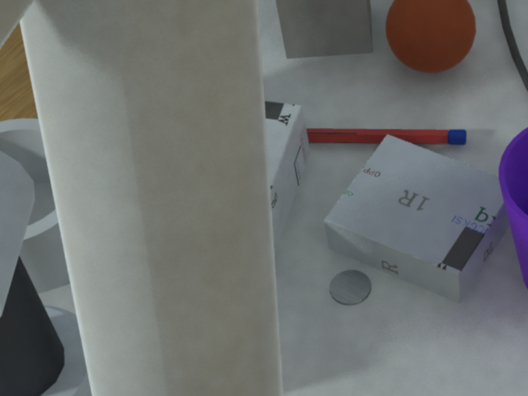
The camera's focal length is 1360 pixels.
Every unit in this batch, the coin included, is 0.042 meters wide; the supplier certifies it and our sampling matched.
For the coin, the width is 0.042 meters.
